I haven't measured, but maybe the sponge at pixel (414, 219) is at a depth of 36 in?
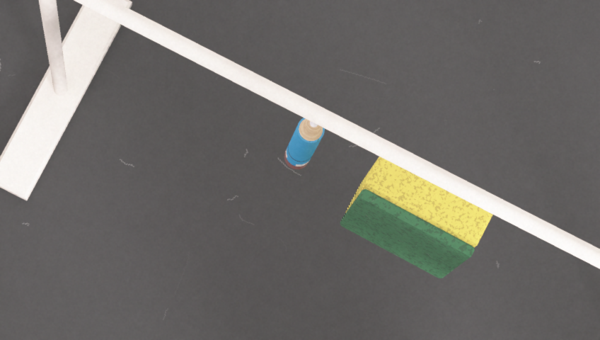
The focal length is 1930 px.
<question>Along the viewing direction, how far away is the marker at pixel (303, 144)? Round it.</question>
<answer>44 in from the camera.</answer>
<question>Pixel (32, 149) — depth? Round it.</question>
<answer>Approximately 53 in.</answer>
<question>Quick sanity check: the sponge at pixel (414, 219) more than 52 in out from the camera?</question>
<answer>no</answer>
